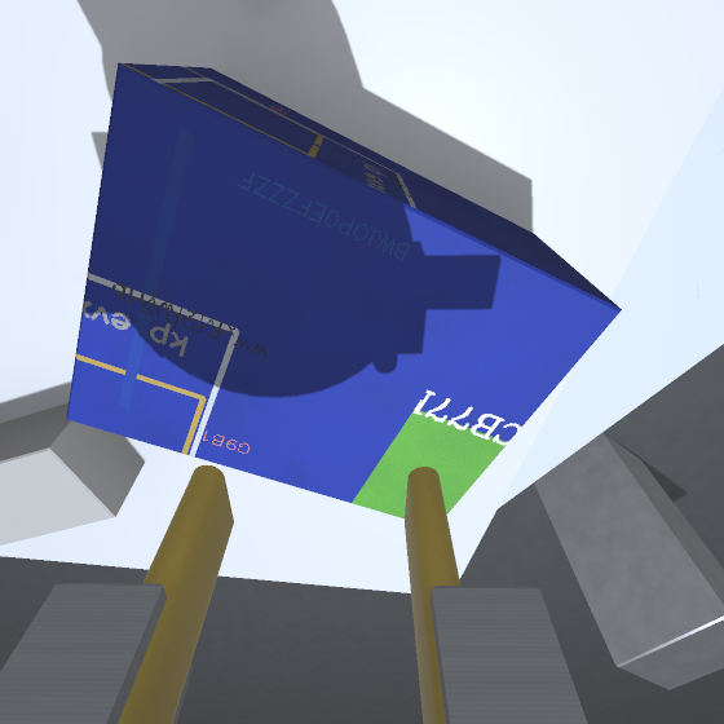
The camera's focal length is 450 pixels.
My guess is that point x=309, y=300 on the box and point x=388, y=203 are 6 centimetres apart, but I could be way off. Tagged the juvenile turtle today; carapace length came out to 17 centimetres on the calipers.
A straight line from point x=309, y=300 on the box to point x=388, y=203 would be 3 centimetres long.
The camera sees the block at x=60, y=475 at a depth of 21 centimetres.
